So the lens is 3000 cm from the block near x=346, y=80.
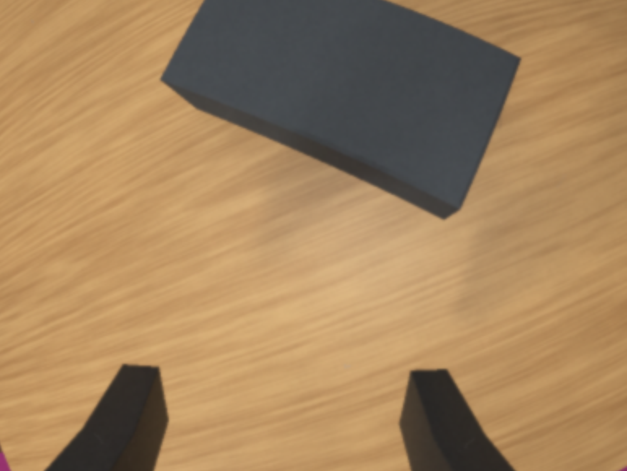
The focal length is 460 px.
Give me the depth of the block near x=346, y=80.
That 3000 cm doesn't fit this picture. I'd estimate 10.1 cm.

